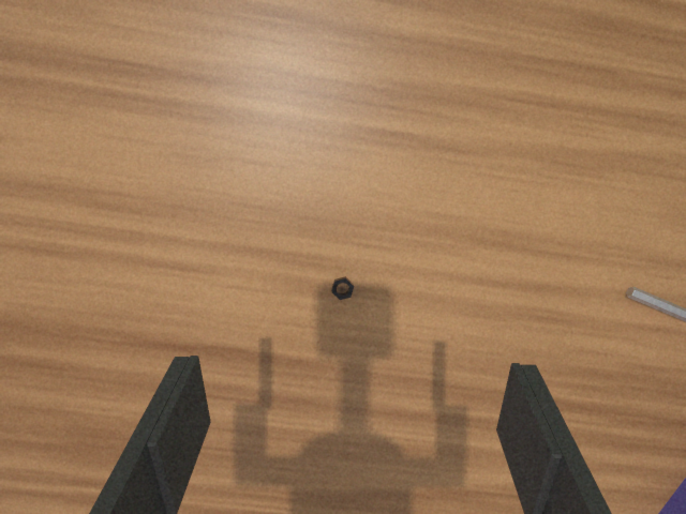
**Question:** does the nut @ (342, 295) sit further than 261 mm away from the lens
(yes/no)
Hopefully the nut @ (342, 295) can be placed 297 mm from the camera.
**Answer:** No

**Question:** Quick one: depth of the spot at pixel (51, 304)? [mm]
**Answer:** 215 mm

